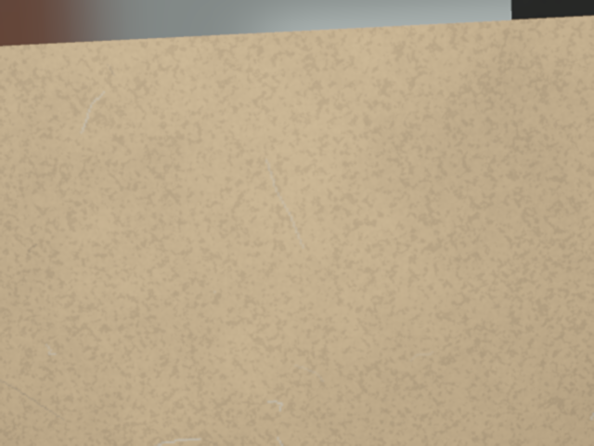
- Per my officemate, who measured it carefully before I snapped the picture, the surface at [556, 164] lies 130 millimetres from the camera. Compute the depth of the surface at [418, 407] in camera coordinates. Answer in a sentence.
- The camera is 137 millimetres from the surface at [418, 407].
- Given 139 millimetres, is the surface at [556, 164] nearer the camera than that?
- Yes.
